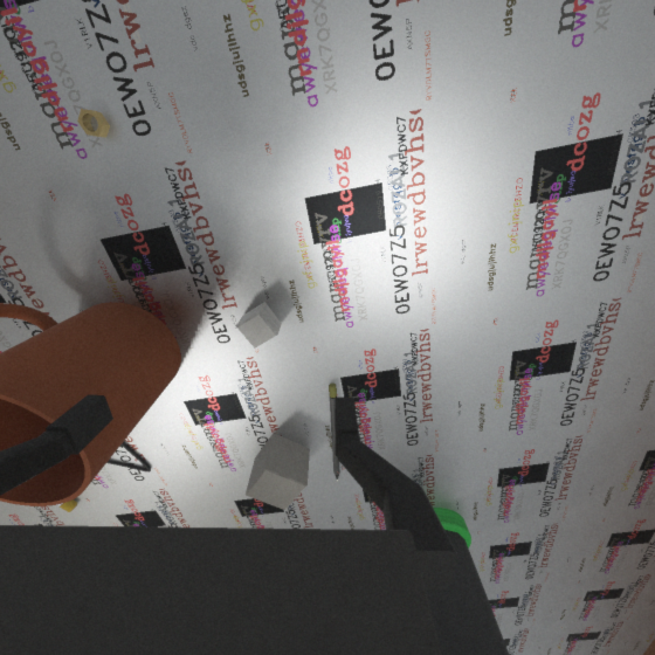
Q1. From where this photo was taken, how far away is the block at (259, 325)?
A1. about 21.5 centimeters

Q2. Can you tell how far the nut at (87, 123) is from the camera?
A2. about 17.6 centimeters

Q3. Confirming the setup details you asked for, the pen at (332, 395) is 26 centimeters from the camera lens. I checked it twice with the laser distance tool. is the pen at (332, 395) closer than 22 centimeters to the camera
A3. nope

